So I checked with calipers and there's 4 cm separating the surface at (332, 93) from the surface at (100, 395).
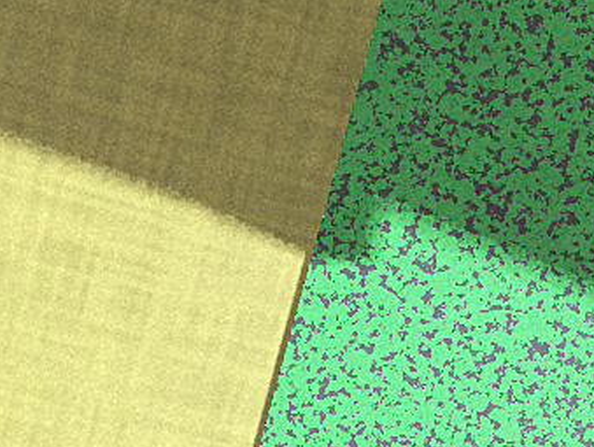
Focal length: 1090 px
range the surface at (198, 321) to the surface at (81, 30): 3.1 cm
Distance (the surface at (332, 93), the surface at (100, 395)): 4 cm
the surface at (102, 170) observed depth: 10.6 cm
